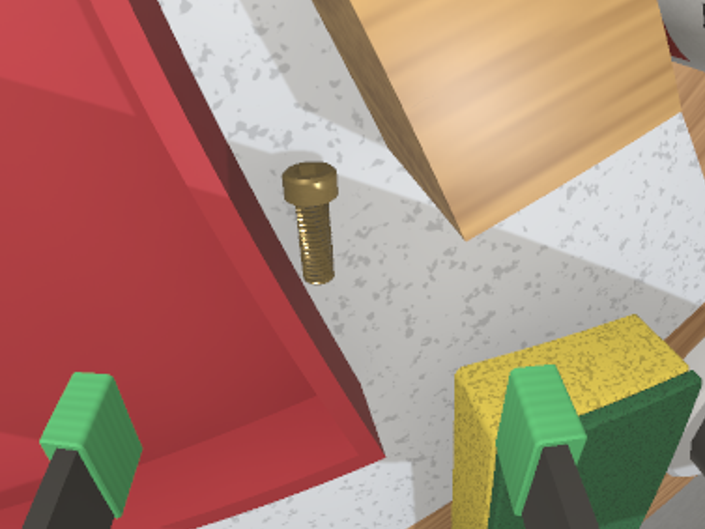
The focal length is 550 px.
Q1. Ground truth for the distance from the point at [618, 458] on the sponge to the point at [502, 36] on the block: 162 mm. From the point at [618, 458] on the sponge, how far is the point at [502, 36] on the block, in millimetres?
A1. 162 mm

